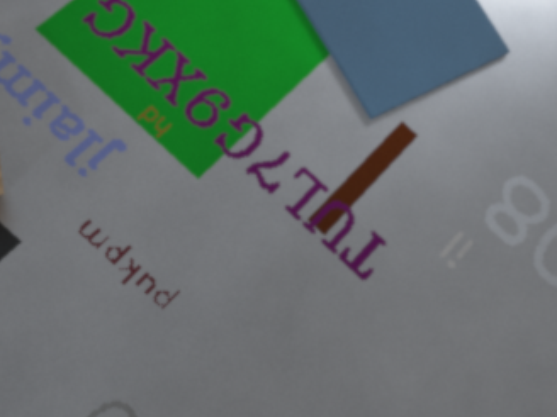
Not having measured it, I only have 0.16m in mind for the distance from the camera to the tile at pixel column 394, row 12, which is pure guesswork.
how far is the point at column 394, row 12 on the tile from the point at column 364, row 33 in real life 0.013m.
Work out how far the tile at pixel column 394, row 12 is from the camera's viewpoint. 0.305m.
